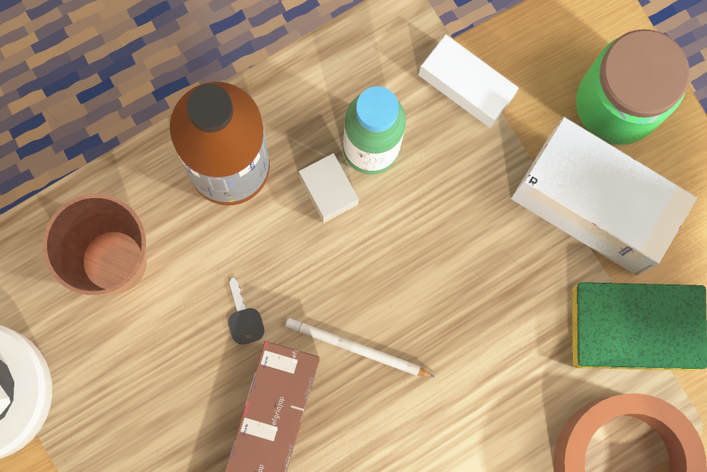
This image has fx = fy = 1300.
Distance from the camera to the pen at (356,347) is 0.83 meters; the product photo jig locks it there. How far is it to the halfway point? 0.415 meters.
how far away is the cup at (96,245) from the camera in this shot About 0.84 meters.
